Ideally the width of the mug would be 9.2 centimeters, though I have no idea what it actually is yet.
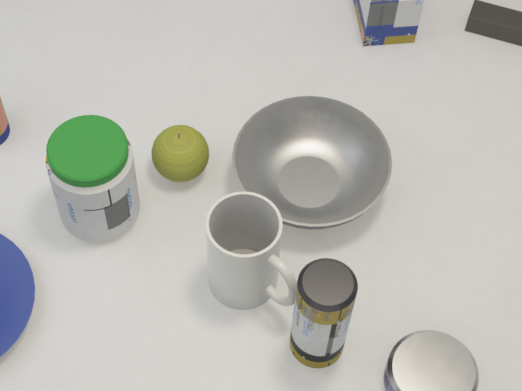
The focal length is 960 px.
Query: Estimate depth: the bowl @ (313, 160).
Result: Looks like 107.1 centimeters.
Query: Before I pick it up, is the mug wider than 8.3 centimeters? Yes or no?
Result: No.
